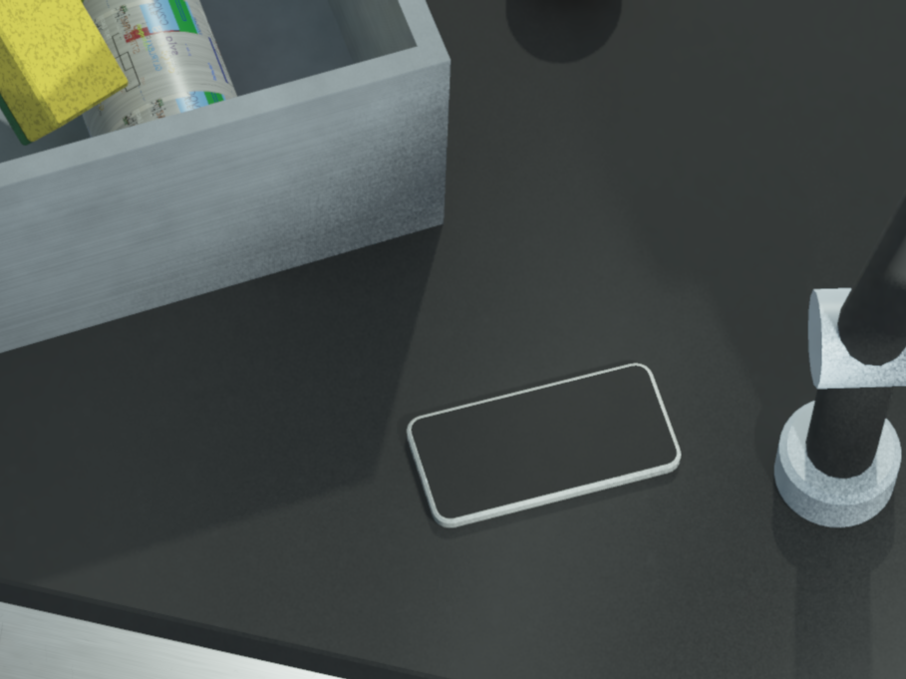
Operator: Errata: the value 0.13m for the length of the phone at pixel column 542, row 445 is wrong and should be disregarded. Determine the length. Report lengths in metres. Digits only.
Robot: 0.14
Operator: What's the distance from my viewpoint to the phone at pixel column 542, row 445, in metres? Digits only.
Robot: 2.1
